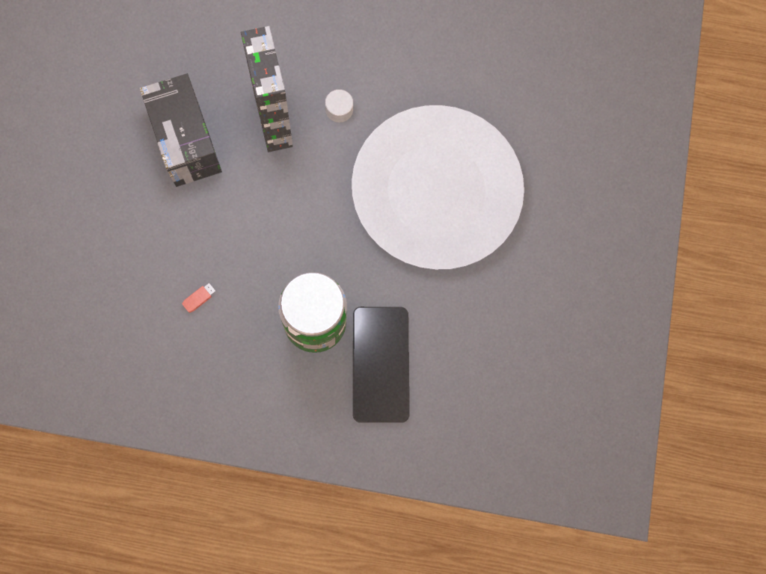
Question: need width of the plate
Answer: 24.3 cm.

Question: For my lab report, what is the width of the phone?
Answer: 7.6 cm.

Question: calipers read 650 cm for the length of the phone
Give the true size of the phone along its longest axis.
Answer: That 650 cm doesn't fit this picture. I'd estimate 15.9 cm.

